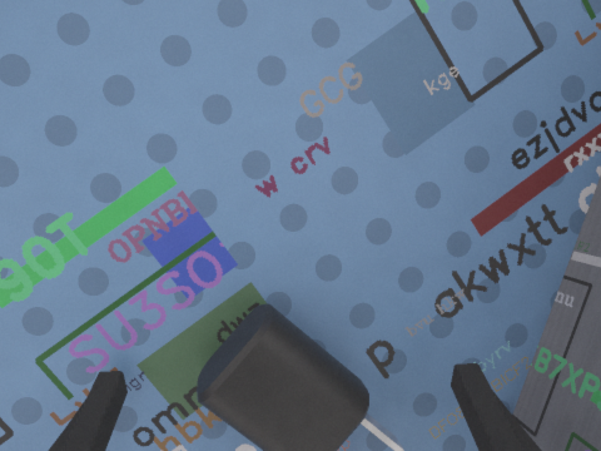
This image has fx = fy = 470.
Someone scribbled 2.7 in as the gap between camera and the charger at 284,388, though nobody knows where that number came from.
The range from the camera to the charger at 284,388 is 3.8 in.
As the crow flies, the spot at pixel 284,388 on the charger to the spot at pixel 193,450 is 1.4 in.
